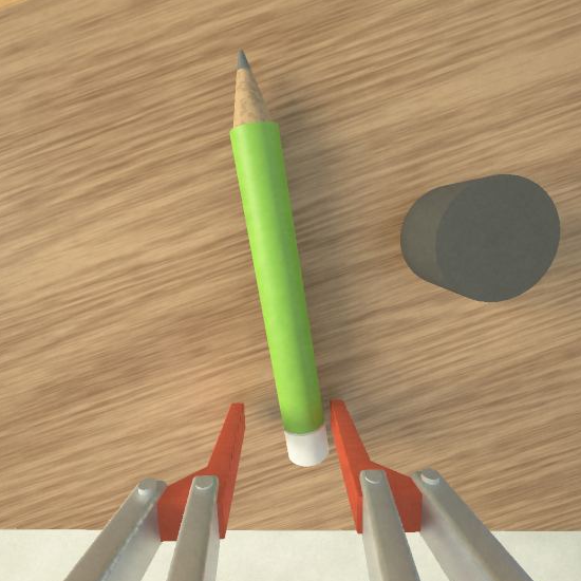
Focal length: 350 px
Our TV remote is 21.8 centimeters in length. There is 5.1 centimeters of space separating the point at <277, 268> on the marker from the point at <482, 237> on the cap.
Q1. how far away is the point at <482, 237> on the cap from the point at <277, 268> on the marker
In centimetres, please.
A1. 5.1 centimeters.

